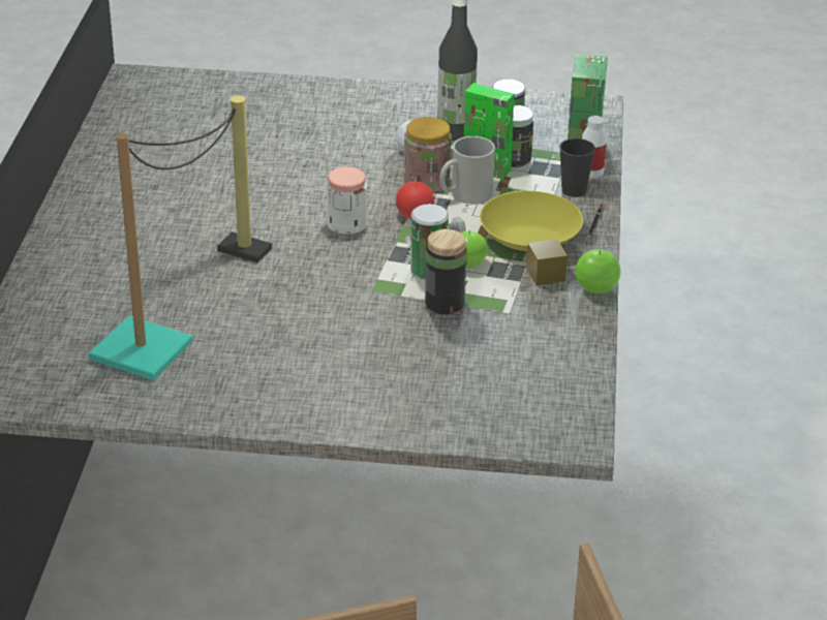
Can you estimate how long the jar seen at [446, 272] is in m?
0.15 m
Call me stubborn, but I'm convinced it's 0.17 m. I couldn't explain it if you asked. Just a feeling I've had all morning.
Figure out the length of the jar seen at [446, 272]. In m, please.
0.15 m
